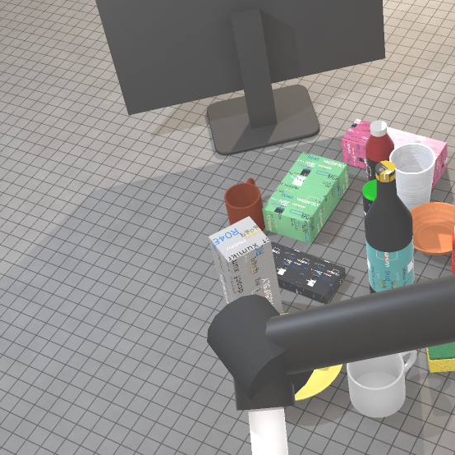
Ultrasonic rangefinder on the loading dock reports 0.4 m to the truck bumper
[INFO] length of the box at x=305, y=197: 0.2 m.
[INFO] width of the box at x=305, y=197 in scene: 0.1 m.
